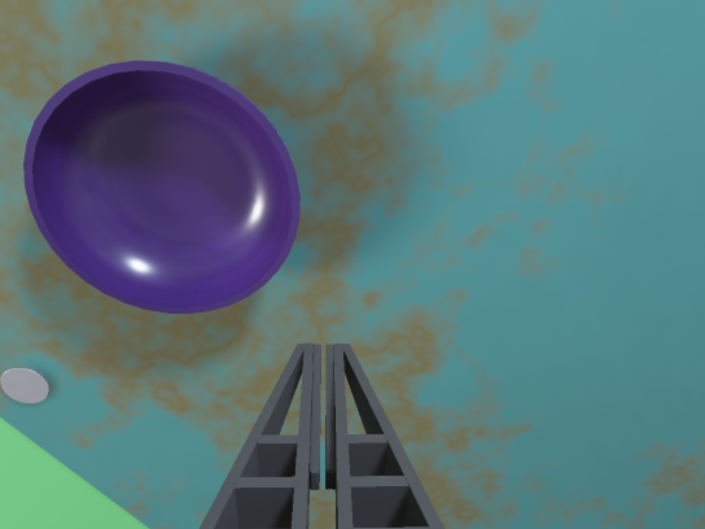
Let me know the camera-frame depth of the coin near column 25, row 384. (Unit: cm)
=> Depth: 27.3 cm.
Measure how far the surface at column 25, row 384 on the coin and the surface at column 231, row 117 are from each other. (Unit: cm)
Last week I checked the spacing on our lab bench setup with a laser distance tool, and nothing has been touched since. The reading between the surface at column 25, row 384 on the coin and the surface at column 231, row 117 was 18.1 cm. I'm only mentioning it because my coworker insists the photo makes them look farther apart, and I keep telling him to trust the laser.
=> From what you told me, 18.1 cm.
